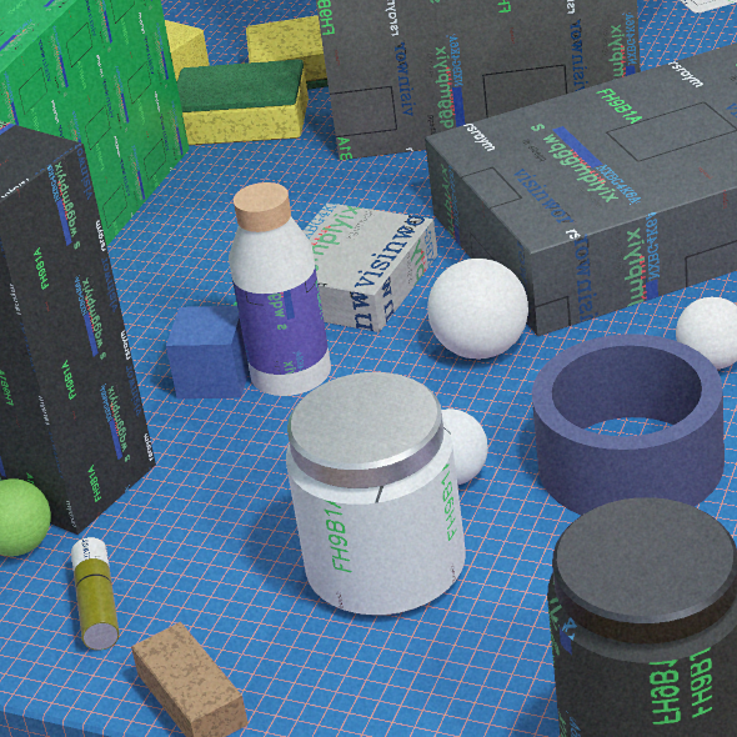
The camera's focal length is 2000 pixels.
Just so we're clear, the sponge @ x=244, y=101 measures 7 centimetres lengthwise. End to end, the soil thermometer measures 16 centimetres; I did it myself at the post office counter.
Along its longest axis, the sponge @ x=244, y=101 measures 7 centimetres.
